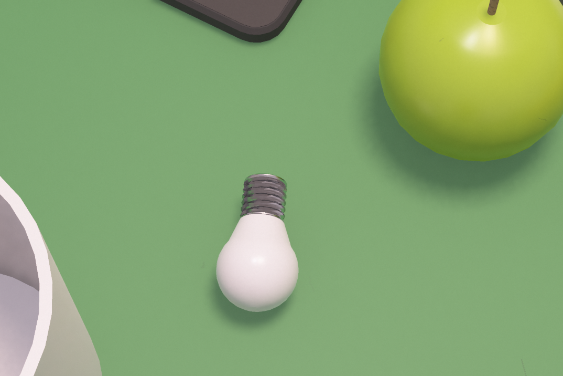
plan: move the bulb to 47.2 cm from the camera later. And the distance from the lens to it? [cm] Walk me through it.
True size ≈ 4.2 cm
Endpoints: (244, 309), (286, 184)
Apparent size = √((286 − 244)² + (309 − 184)²) = 132 px
Focal length ≈ 1250 px
Depth = focal length × true size / apparent size = 1250 × 4.2 / 132 = 39.8 cm
